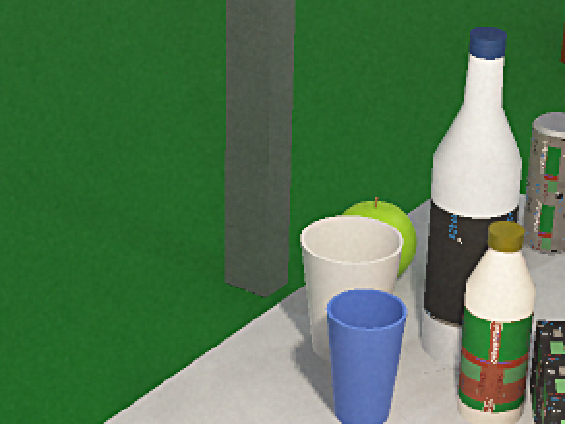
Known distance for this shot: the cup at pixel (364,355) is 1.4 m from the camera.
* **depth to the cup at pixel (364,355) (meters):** 1.4
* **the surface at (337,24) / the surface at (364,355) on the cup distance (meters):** 2.68
